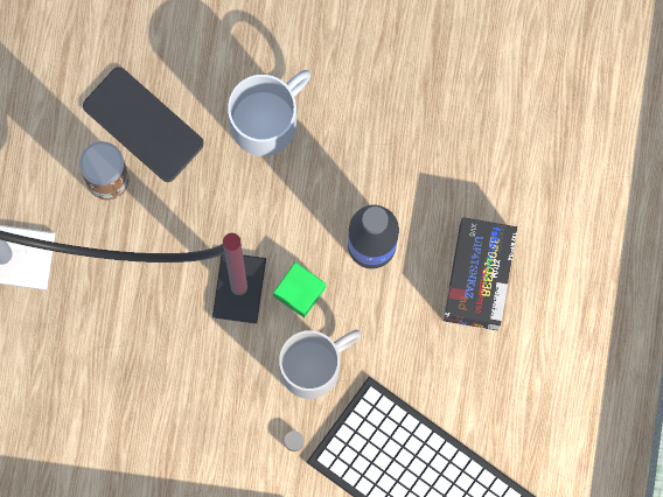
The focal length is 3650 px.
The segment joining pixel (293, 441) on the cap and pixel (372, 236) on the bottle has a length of 0.3 m.
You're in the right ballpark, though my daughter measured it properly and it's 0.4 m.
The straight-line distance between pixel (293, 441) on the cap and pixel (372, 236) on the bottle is 0.4 m.
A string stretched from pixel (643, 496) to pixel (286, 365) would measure 0.6 m.
